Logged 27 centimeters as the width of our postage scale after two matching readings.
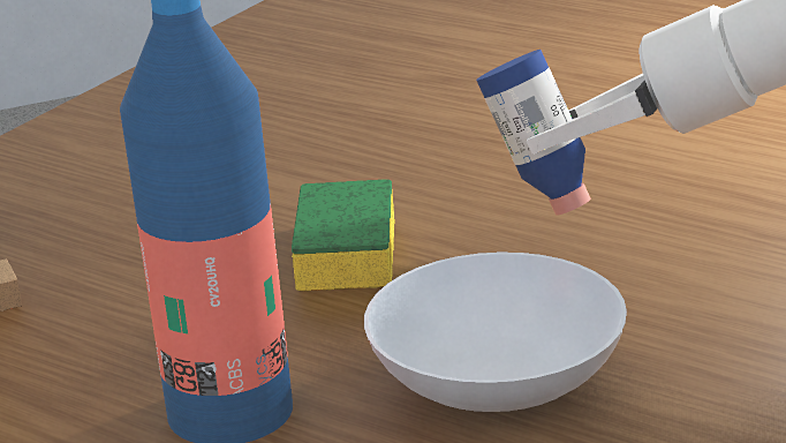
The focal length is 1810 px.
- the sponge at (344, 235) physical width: 8 centimeters
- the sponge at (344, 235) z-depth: 139 centimeters
